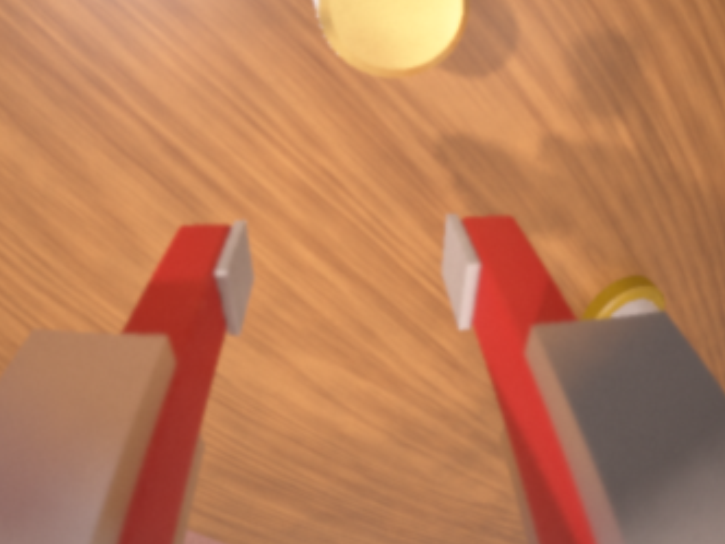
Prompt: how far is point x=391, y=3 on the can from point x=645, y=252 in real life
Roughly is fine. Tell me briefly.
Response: Around 36 centimetres, point to point.

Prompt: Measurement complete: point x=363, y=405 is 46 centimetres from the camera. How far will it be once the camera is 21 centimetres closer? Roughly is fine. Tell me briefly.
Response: Going by the figure you gave, it's 25 centimetres.

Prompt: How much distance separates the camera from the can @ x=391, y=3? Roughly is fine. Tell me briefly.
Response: The camera is 14 centimetres from the can @ x=391, y=3.

